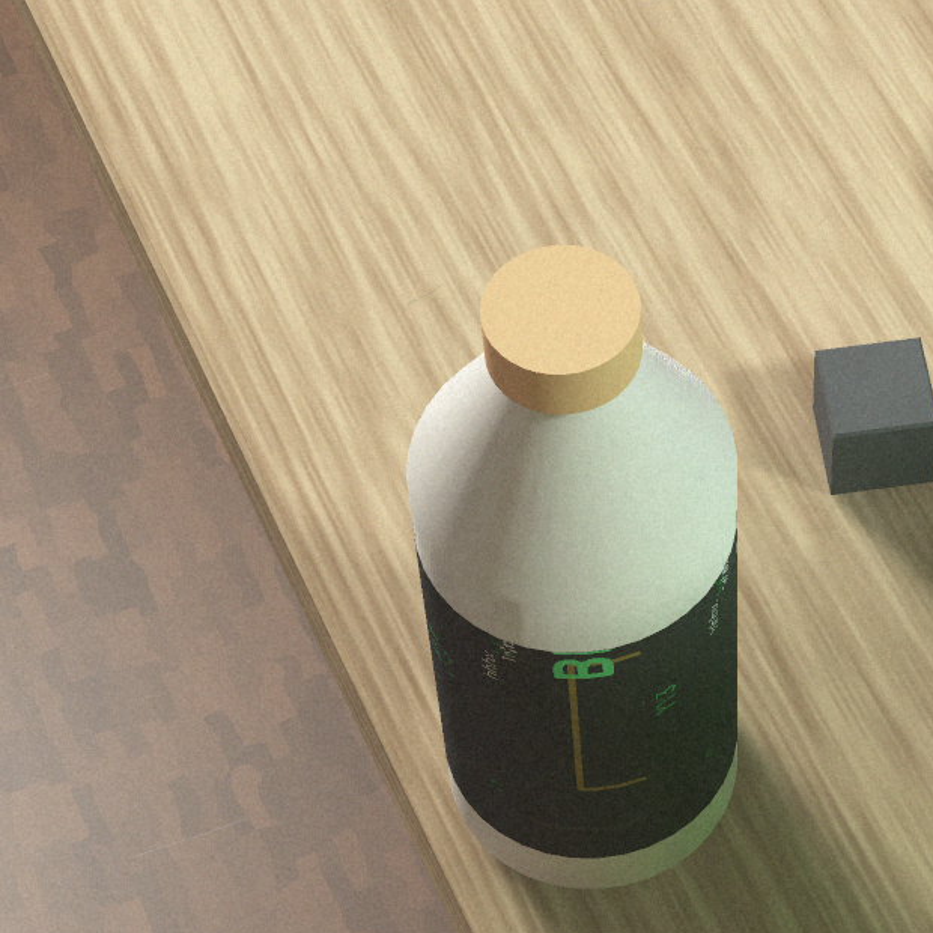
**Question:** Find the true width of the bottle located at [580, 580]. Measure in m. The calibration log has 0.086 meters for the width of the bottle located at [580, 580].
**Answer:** 0.086 meters

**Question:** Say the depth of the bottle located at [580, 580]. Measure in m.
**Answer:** around 0.89 meters

